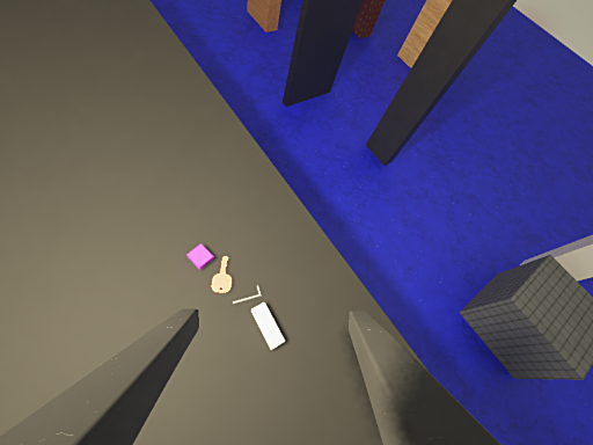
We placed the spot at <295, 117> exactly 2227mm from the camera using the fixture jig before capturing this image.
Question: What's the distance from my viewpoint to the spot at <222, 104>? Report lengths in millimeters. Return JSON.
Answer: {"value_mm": 698}

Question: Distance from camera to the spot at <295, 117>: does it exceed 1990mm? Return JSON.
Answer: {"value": true}

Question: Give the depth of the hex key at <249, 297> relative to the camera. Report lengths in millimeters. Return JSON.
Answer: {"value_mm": 503}

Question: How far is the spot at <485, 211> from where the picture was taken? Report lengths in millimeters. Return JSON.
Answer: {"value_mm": 2190}

